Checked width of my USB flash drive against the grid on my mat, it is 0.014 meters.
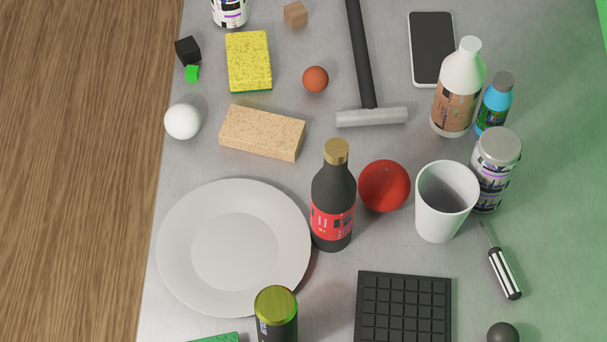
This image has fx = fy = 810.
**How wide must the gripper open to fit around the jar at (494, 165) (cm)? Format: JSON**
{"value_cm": 6.1}

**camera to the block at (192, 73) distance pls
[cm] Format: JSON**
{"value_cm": 131.4}

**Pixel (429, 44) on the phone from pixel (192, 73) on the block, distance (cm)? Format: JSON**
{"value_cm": 39.7}

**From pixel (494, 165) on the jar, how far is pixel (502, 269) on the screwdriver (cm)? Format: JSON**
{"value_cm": 15.1}

